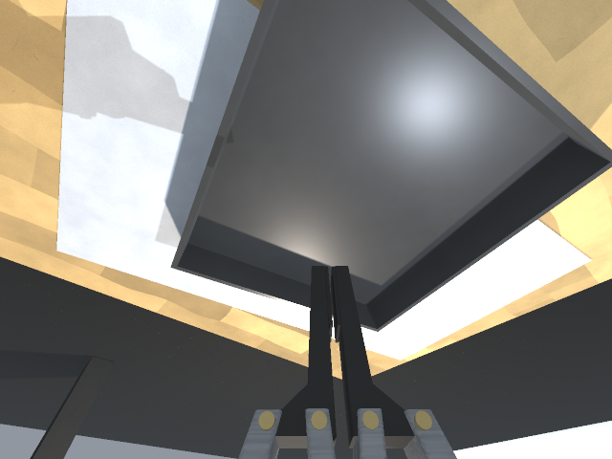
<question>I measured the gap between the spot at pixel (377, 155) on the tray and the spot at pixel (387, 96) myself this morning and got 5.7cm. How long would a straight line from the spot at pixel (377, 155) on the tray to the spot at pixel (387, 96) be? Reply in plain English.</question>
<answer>Straight-line distance, the spot at pixel (377, 155) on the tray to the spot at pixel (387, 96): 5.7cm.</answer>
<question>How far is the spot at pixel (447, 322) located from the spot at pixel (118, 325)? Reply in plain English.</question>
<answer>Going straight from the spot at pixel (447, 322) to the spot at pixel (118, 325) covers 240.3cm.</answer>
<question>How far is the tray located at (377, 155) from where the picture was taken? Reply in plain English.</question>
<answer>The camera sees the tray located at (377, 155) at a depth of 28.1cm.</answer>
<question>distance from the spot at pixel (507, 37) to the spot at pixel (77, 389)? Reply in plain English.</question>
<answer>The distance from the spot at pixel (507, 37) to the spot at pixel (77, 389) is 321.9cm.</answer>
